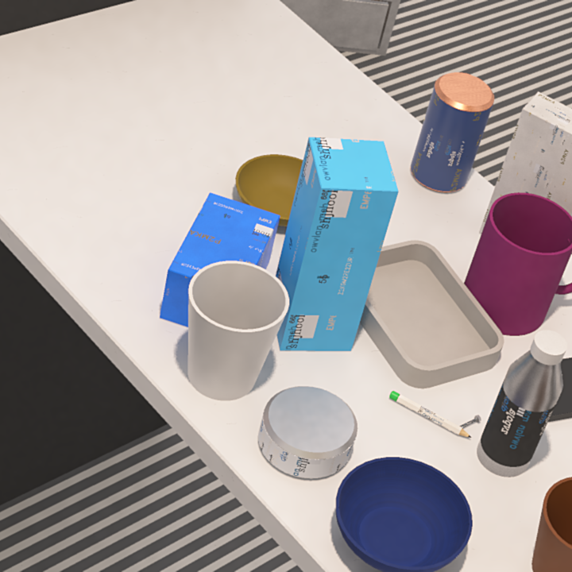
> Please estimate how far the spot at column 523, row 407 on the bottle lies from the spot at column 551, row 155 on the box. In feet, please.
About 1.1 ft
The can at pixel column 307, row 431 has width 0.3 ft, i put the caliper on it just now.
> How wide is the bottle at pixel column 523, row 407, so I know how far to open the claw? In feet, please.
About 0.2 ft
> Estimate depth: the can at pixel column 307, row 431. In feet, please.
About 4.8 ft
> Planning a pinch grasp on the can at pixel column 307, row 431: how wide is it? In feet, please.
0.3 ft
